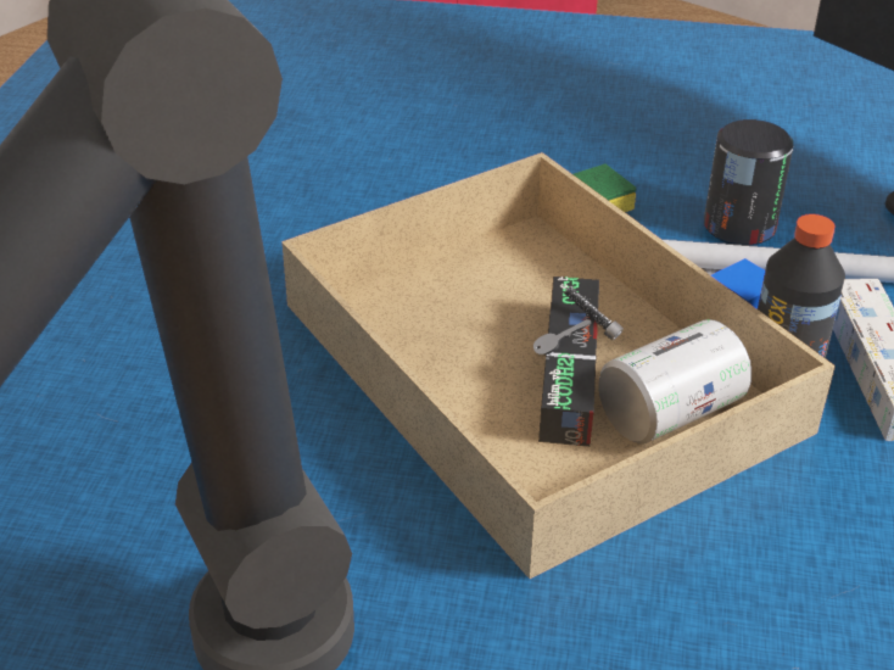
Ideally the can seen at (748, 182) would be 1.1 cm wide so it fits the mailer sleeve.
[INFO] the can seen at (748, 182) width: 7.2 cm
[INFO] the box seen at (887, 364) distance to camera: 108.1 cm
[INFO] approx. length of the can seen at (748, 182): 12.5 cm
